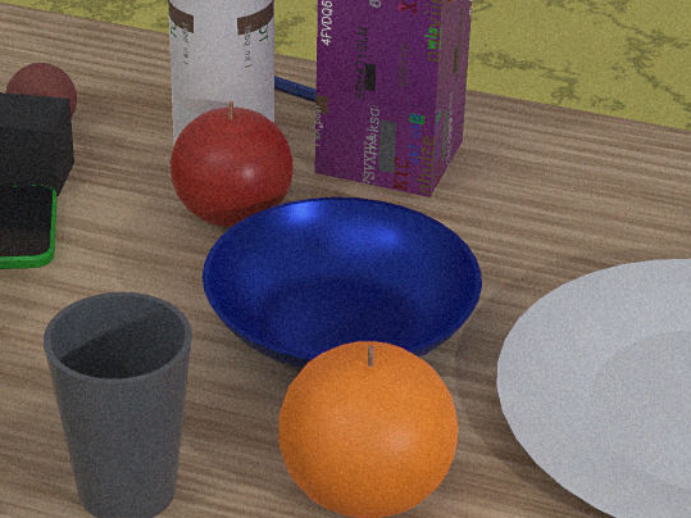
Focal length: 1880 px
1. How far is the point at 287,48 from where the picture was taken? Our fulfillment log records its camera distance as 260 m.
260 m can't be right. It looks like about 259.6 cm.
